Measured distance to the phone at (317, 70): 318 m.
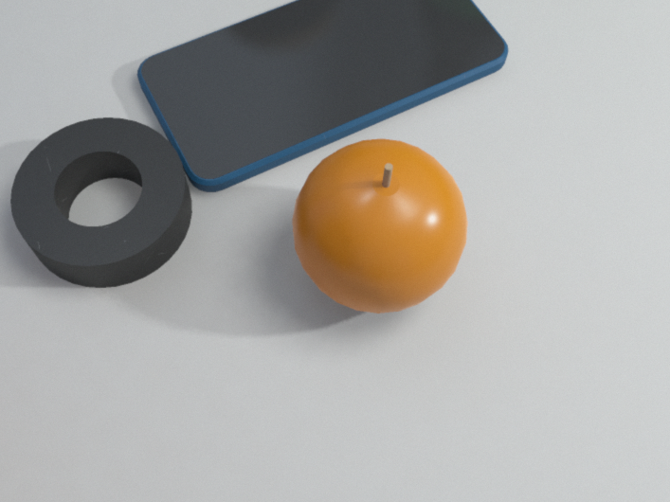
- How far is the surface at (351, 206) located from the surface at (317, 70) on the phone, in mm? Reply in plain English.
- Approximately 102 millimeters.
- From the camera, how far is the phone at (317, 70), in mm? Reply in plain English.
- It looks closer to 318 millimeters, so I'd double-check that 318 m.
